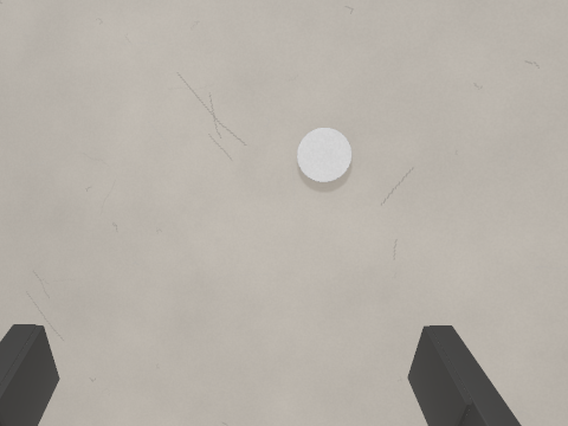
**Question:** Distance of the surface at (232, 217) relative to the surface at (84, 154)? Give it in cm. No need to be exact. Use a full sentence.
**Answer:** A straight line from the surface at (84, 154) to the surface at (232, 217) would be 6 centimetres long.

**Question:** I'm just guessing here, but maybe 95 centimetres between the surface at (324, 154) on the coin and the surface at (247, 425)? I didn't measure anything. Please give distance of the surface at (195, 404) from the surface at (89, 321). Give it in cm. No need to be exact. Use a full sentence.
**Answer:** The 3D distance between the surface at (195, 404) and the surface at (89, 321) comes to 5 centimetres.

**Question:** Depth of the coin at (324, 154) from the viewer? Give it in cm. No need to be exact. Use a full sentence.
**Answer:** The camera depth at the coin at (324, 154) is 14 centimetres.

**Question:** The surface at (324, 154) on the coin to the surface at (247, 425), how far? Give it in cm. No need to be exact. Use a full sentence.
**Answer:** Measured point to point, the surface at (324, 154) on the coin and the surface at (247, 425) are 10 centimetres apart.

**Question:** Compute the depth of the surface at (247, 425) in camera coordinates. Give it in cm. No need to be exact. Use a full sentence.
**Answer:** The depth of the surface at (247, 425) is 15 centimetres.

